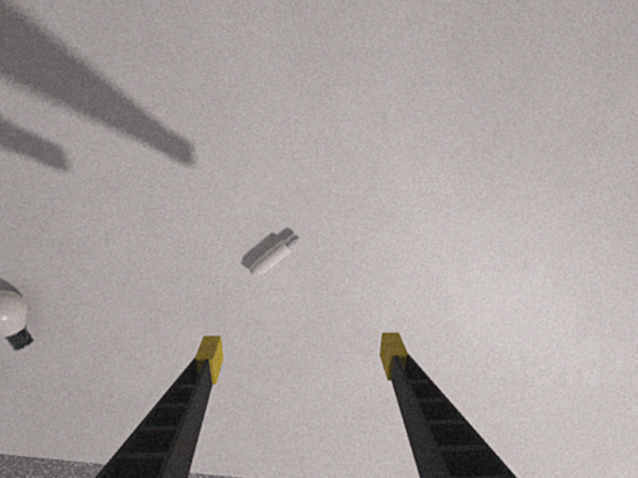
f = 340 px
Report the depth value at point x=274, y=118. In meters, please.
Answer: About 0.233 m.
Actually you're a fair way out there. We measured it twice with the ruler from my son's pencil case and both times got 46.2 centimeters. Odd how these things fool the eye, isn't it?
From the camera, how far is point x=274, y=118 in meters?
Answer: The depth is 0.462 m.
